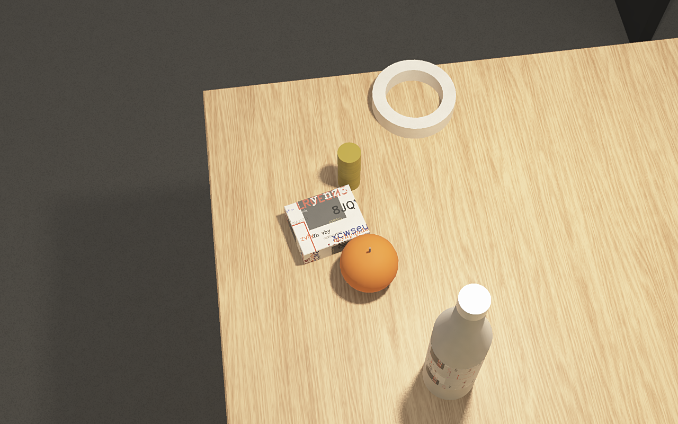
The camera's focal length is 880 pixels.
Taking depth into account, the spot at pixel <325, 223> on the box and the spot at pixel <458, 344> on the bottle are 275 mm apart.
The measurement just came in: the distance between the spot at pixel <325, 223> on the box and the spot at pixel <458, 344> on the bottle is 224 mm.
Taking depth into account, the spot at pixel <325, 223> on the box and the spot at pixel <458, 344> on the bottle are 224 mm apart.
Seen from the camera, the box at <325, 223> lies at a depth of 871 mm.
